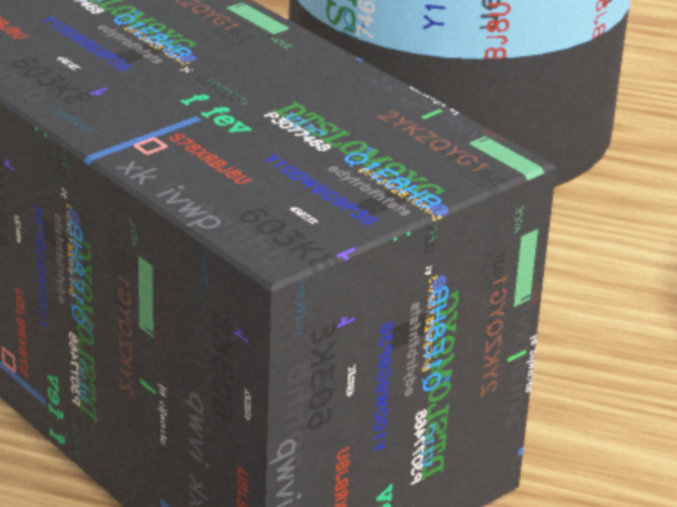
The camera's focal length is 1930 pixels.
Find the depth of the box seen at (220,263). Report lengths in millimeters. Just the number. 324
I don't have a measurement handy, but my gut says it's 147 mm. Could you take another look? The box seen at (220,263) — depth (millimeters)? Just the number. 324
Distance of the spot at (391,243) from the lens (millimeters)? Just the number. 331
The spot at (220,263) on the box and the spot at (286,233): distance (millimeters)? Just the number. 13
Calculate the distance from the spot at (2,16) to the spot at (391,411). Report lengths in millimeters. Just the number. 119
